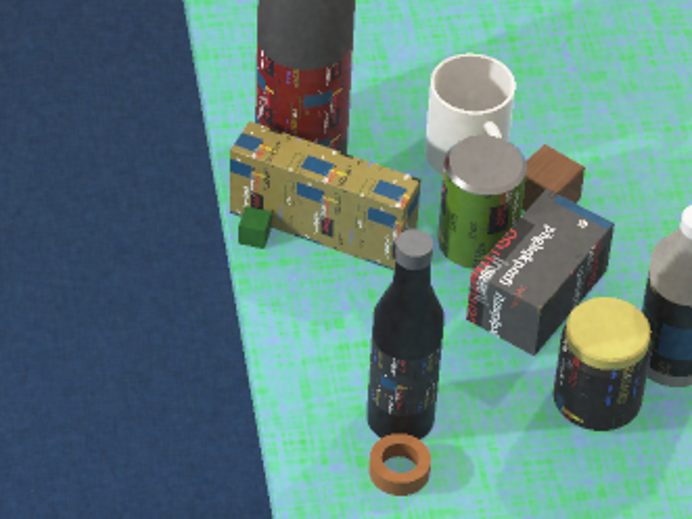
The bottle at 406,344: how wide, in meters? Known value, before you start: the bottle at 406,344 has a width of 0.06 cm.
It looks closer to 0.06 m, so I'd double-check that 0.06 cm.
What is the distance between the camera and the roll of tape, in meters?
Roughly 2.46 m
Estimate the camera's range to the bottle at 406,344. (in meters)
Roughly 2.41 m
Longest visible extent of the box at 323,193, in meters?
Roughly 0.18 m
